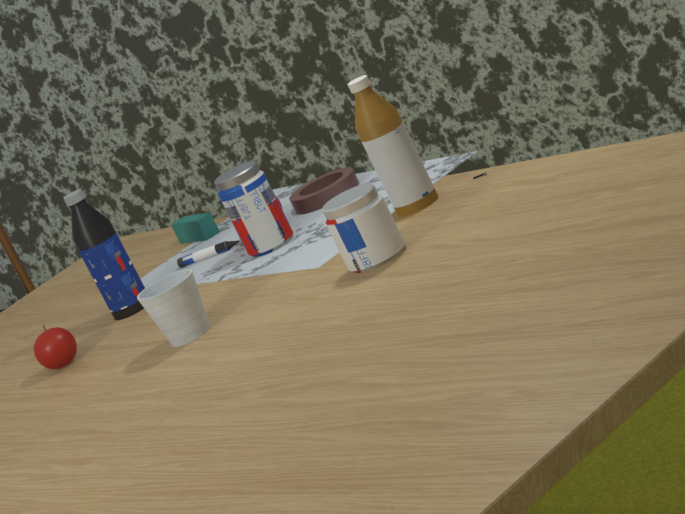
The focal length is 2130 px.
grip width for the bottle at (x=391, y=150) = 6 centimeters
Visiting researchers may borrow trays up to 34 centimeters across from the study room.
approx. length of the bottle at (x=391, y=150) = 20 centimeters
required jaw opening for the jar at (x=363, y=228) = 8 centimeters
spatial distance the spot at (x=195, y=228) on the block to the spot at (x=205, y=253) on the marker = 14 centimeters
